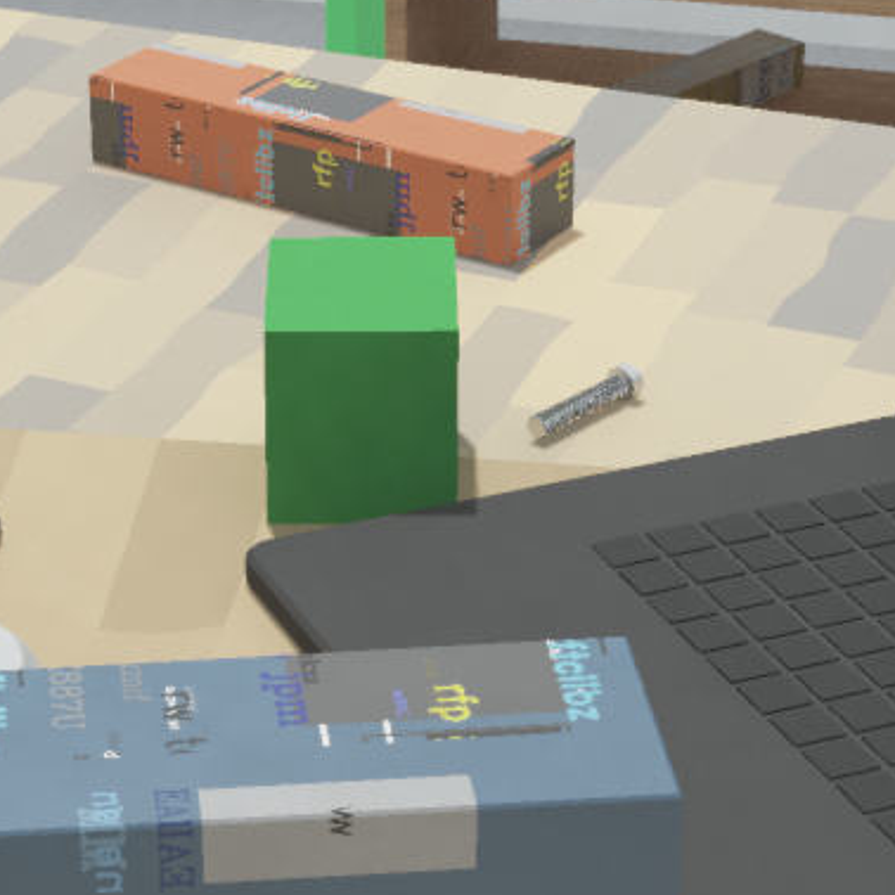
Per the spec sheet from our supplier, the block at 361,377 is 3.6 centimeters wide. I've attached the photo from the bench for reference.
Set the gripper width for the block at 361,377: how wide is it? 3.6 centimeters
